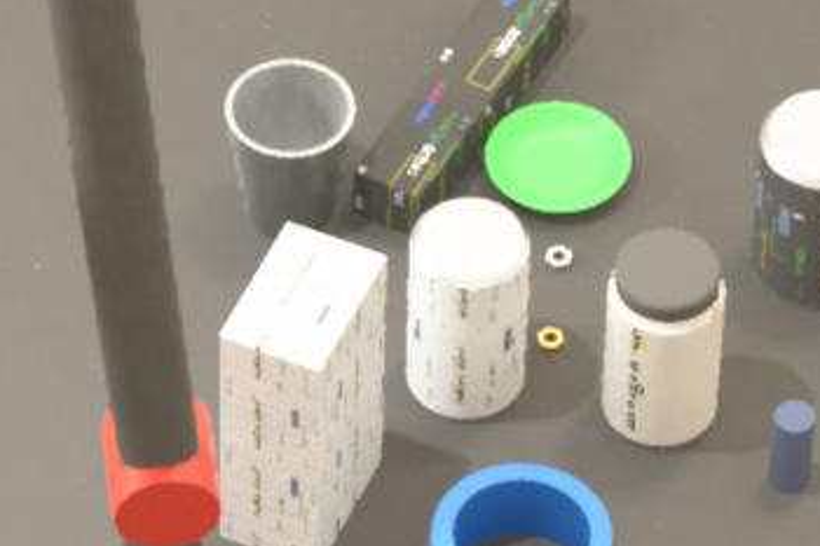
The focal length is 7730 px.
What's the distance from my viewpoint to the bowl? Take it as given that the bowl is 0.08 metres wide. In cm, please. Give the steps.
True size ≈ 8.0 cm (given)
Endpoints: (486, 157), (629, 157)
Size in pixels = 629 − 486 = 143 px
Distance from the camera = focal length × true size ÷ size in pixels = 7730 × 8.0 ÷ 143 = 432.4 cm
